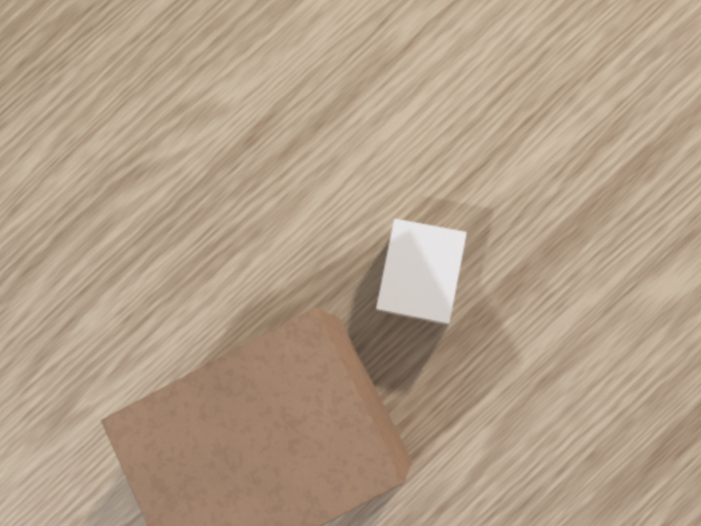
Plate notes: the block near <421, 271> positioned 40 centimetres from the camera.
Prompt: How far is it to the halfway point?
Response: 20 centimetres

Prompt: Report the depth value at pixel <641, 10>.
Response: 42.5 centimetres

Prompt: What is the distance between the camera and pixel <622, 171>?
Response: 41.6 centimetres

